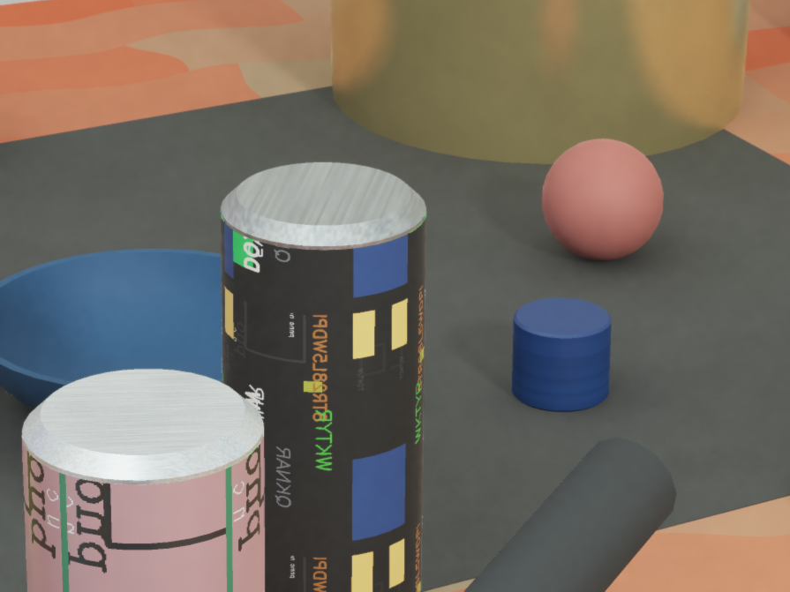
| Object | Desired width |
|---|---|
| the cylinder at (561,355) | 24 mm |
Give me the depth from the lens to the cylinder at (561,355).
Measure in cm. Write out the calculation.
Real size: about 3.1 cm
Opposite edges: (513, 353), (609, 356)
Apparent size = sqrt((609 - 513)^2 + (356 - 353)^2) = 96 px
Focal length: about 3320 px
Distance from the camera = focal length * real size / apparent size = 3320 * 3.1 / 96 = 107.2 cm
